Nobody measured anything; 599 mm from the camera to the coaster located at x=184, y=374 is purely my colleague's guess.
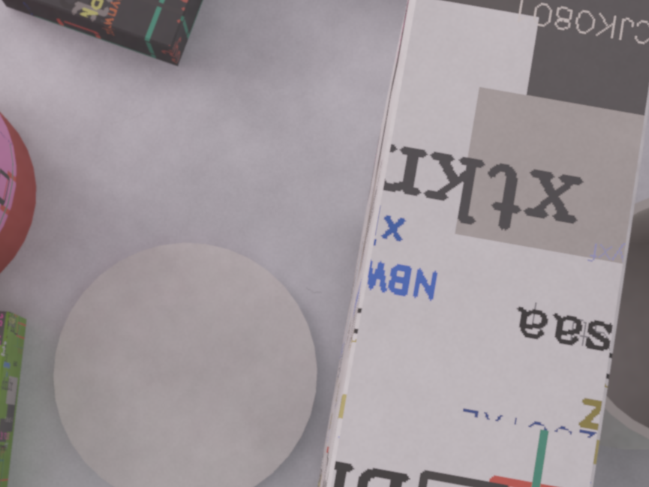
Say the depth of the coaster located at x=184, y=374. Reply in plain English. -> Maybe 562 mm.
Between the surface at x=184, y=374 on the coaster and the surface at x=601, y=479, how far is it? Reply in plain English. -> Close to 167 mm.
